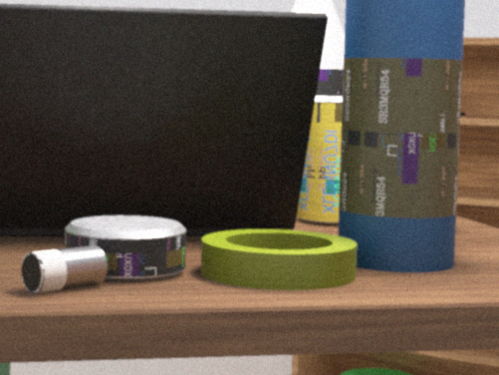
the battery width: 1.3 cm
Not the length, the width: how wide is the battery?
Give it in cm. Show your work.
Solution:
Real span ≈ 1.3 cm, as given
No estimate is needed, so the answer is 1.3 cm.
